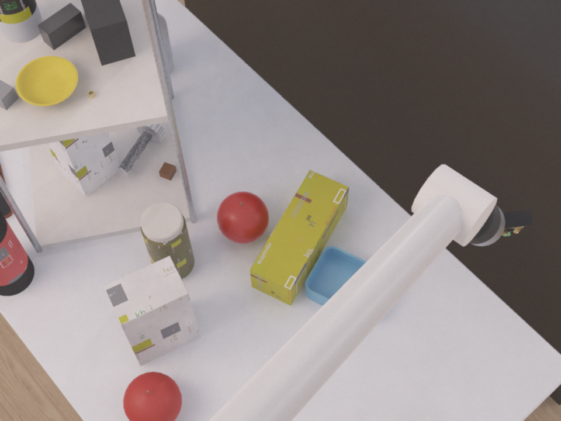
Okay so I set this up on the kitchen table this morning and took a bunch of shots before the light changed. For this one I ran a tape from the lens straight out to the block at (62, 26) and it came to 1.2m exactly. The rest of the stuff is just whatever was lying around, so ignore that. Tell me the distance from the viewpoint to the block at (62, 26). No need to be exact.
1.2m
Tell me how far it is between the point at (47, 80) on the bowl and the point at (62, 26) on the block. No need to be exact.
0.08m
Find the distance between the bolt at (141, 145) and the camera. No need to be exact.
1.44m
